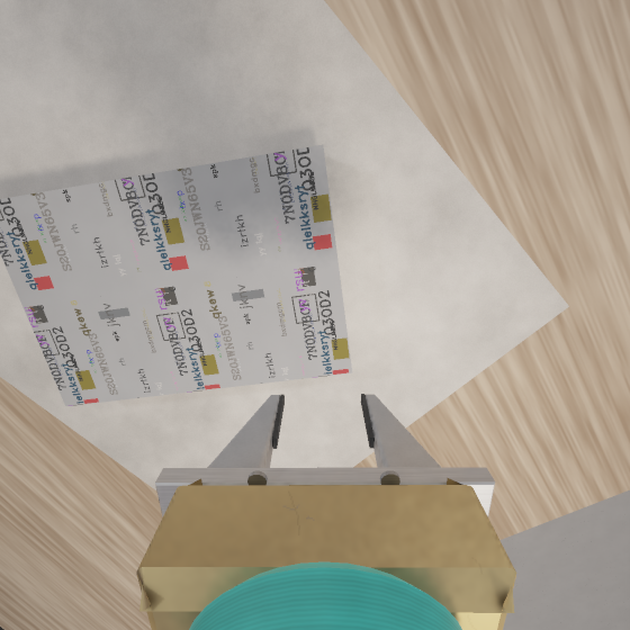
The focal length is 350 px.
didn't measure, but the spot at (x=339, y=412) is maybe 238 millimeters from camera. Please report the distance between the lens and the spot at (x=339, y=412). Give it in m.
0.304 metres

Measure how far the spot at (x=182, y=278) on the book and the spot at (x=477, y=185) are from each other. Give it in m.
0.213 metres

